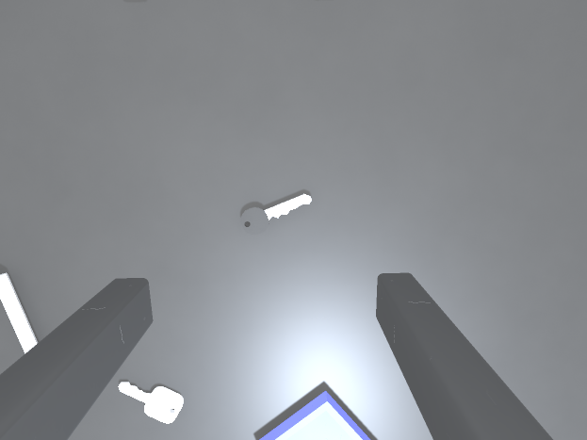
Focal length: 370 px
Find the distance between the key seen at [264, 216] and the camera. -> 253 millimetres
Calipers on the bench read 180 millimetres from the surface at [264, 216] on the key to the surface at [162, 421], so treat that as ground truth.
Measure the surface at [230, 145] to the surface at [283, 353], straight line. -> 158 millimetres
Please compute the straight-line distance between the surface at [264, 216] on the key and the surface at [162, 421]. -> 180 millimetres
